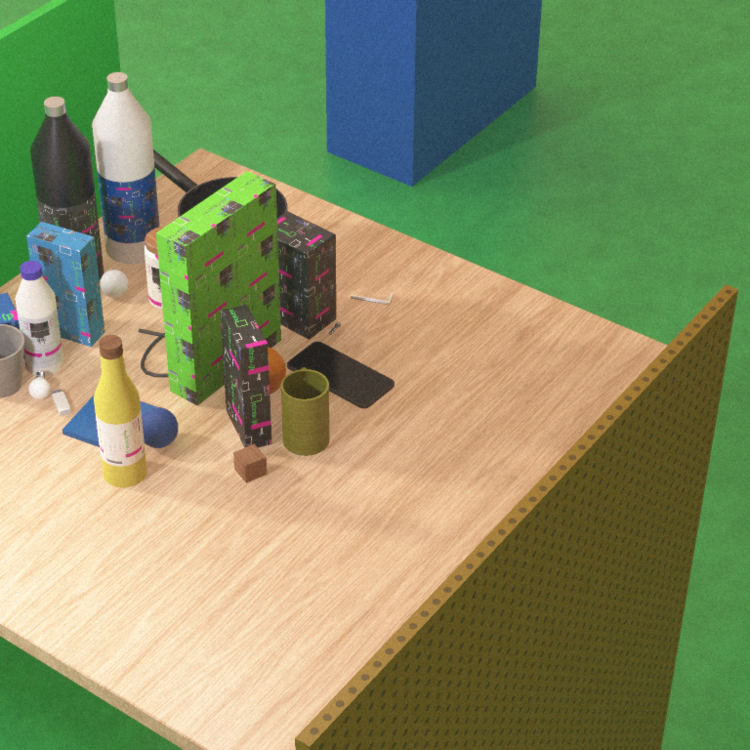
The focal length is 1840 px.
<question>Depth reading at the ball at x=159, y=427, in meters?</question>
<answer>2.52 m.</answer>
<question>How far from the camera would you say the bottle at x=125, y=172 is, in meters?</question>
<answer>2.77 m.</answer>
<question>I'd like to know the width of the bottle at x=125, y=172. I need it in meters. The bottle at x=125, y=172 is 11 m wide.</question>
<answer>It looks closer to 0.09 m, so I'd double-check that 11 m.</answer>
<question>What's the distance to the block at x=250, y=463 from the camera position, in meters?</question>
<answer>2.49 m.</answer>
